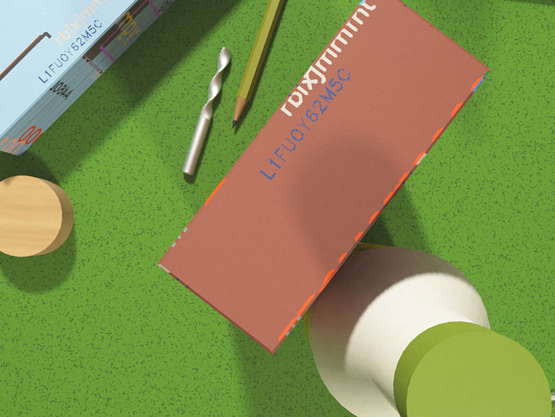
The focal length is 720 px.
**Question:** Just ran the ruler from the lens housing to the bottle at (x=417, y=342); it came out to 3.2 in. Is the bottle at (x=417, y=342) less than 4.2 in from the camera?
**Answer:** Yes

